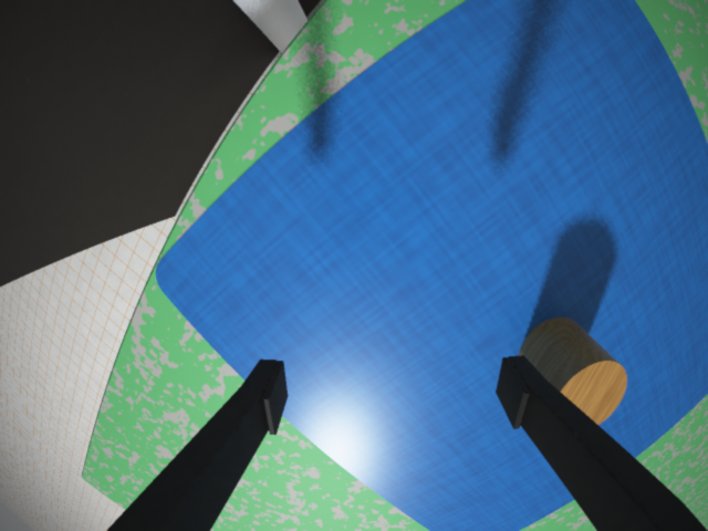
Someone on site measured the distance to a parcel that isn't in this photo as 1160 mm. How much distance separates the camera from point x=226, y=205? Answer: approximately 177 mm
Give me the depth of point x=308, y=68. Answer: approximately 156 mm
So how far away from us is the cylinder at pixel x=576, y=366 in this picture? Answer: approximately 142 mm
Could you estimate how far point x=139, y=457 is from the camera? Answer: approximately 241 mm
